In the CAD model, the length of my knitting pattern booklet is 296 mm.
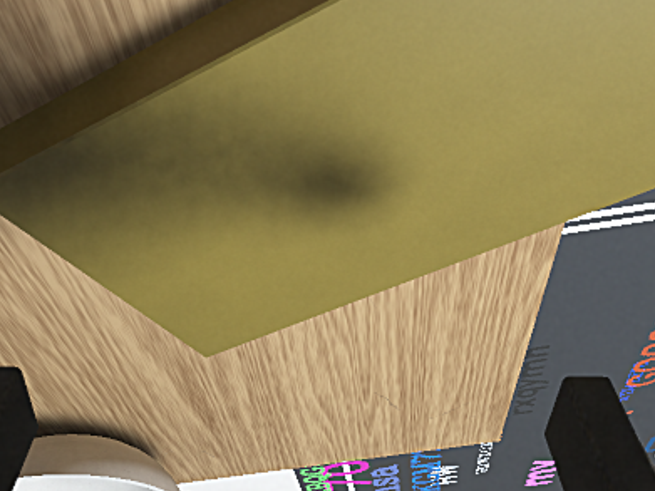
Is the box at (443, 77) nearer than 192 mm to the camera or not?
Yes
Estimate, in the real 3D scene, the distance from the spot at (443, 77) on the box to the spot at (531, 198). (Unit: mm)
About 56 mm
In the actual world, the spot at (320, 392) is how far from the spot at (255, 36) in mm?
About 213 mm
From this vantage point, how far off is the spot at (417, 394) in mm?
About 336 mm
